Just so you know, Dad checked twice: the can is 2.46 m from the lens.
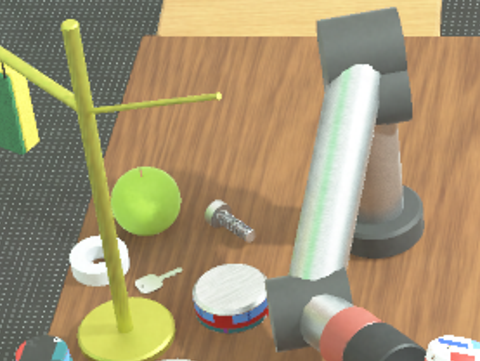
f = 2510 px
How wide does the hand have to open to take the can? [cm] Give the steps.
Distance from the camera: about 246.0 cm (as stated)
Endpoints: (194, 298), (265, 298)
Apparent size = 265 - 194 = 71 px
Real size = distance from the camera * apparent size / focal length = 246.0 * 71 / 2510 = 7.0 cm
